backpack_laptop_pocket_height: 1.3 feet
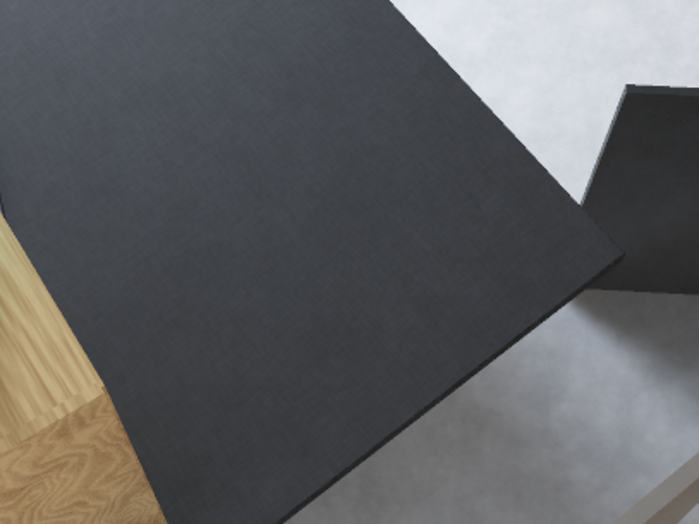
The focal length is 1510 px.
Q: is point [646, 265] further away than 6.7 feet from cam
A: yes
